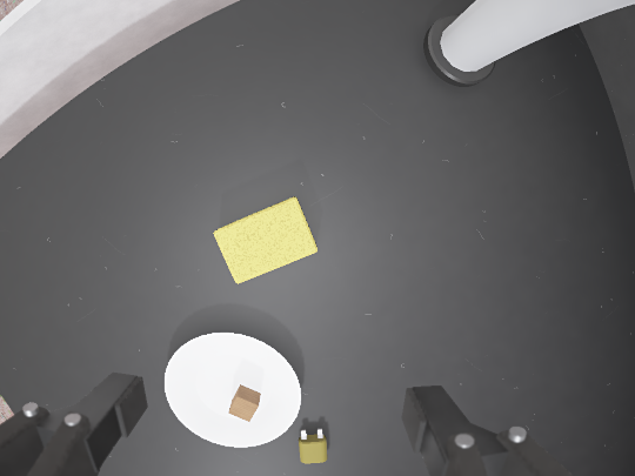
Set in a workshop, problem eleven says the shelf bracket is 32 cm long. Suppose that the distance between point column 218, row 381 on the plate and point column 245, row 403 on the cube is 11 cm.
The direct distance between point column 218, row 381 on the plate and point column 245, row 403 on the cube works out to 11 cm.
